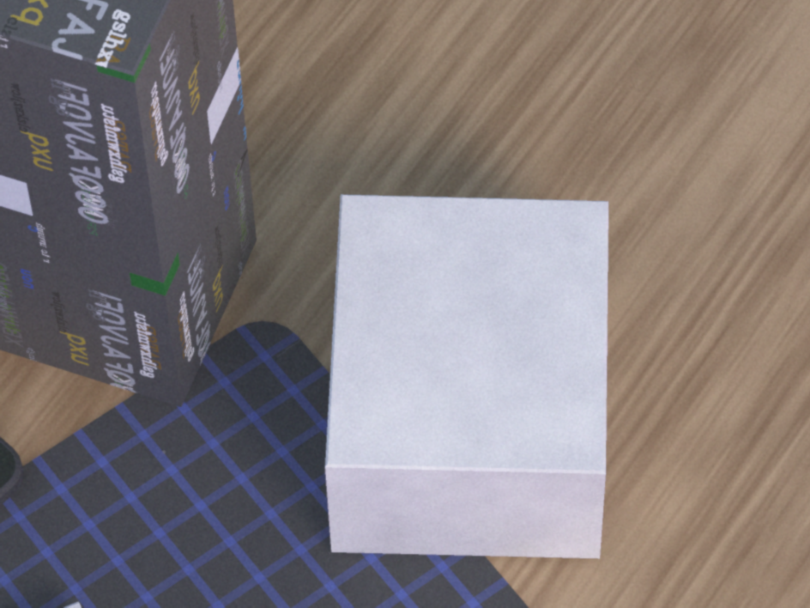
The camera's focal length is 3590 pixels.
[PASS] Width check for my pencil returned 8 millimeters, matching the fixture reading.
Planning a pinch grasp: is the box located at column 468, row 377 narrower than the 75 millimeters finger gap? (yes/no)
no
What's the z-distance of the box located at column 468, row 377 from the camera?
1183 millimeters
